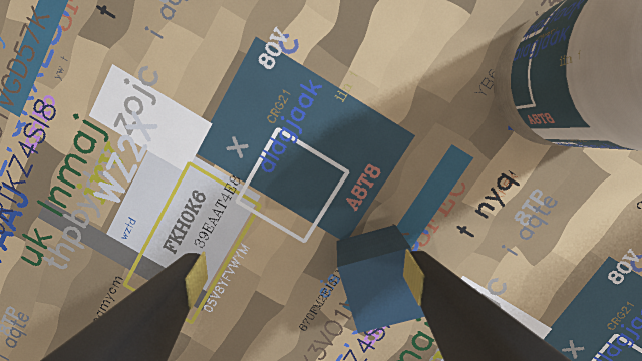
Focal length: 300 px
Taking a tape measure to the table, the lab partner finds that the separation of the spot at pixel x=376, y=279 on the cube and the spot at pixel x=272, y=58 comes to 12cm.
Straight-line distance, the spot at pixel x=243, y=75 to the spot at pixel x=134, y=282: 13.6cm.
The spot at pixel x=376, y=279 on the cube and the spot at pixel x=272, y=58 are 12cm apart.
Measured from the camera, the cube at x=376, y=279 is 13.5cm away.
